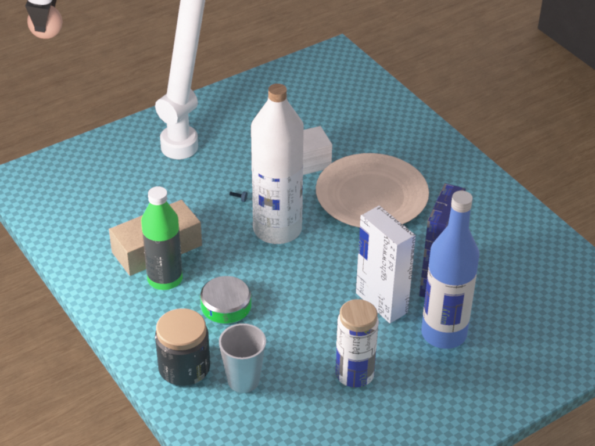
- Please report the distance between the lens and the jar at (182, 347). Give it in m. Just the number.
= 1.95
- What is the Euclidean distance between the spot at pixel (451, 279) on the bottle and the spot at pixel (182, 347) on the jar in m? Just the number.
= 0.43
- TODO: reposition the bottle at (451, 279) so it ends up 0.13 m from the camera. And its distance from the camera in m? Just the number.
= 1.97
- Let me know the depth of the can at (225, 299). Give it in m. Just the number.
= 2.11
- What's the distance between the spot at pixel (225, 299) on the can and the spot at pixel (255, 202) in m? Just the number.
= 0.2
